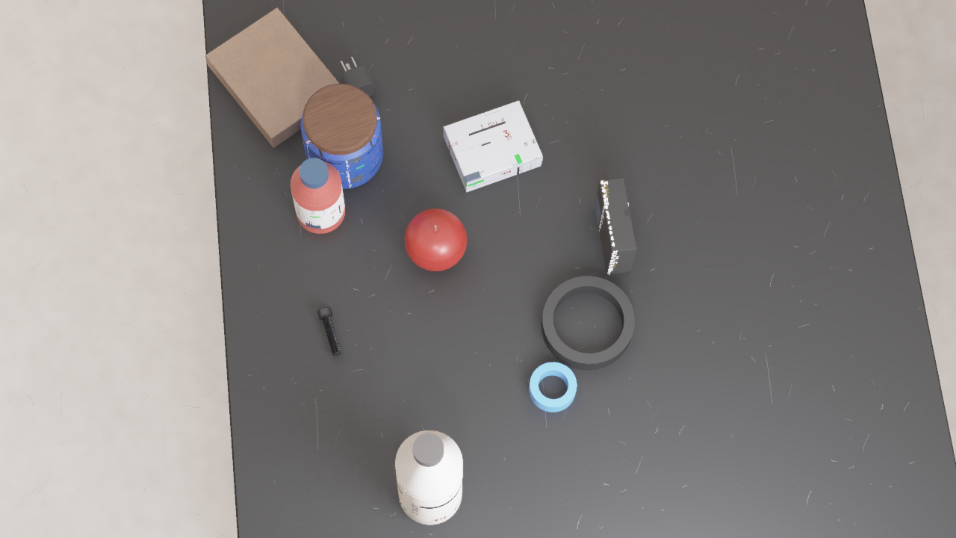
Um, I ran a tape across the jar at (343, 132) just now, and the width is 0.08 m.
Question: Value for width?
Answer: 0.08 m

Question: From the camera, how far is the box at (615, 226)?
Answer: 1.89 m

